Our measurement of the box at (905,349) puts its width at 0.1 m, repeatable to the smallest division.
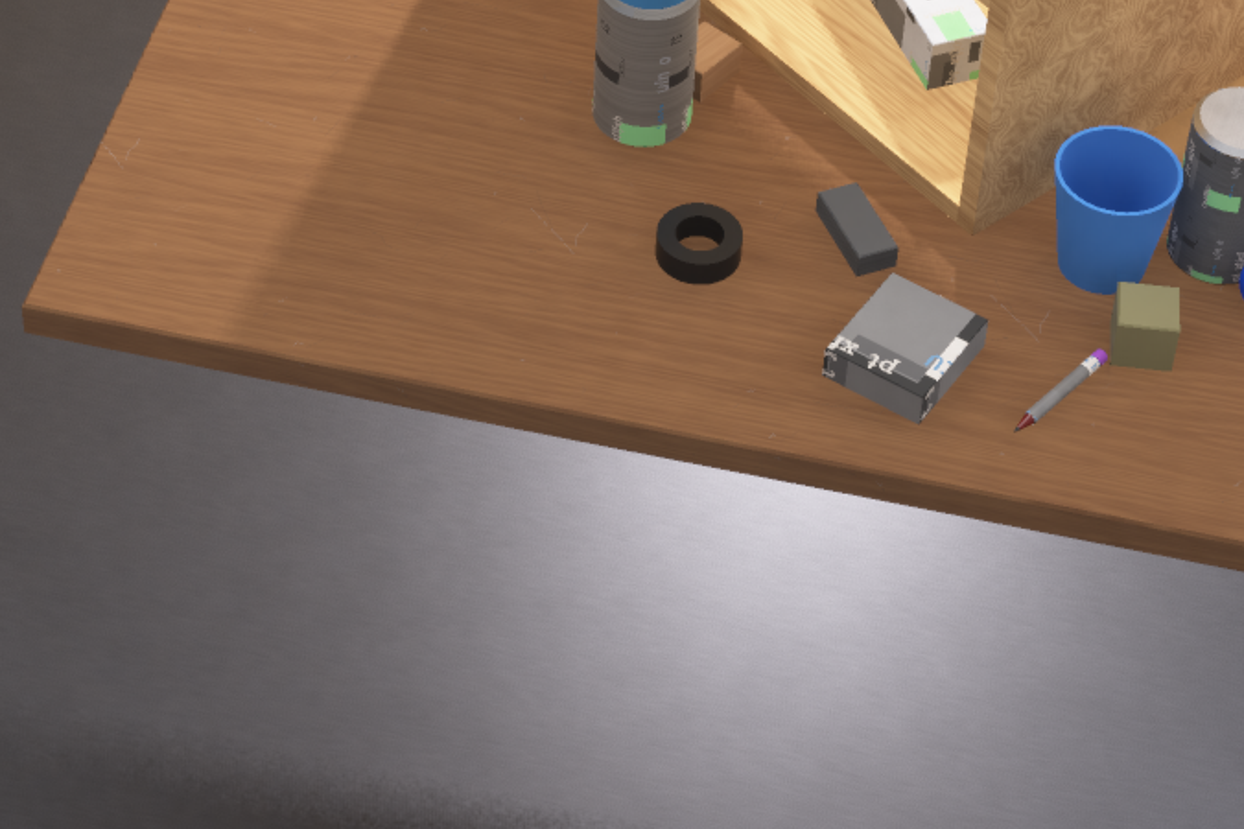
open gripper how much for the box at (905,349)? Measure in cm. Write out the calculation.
Real size ≈ 10.0 cm, as given
No estimate is needed, so the answer is 10.0 cm.
